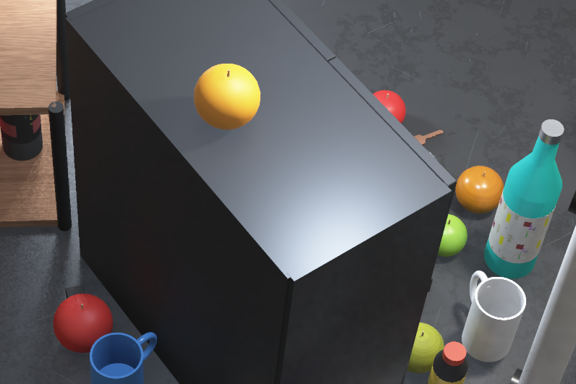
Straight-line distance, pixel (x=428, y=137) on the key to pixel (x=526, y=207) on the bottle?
approx. 0.32 m
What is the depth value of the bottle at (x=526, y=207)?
approx. 2.1 m
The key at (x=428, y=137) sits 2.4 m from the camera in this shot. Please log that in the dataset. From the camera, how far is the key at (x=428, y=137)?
2.4 m
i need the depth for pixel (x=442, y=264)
approx. 2.26 m
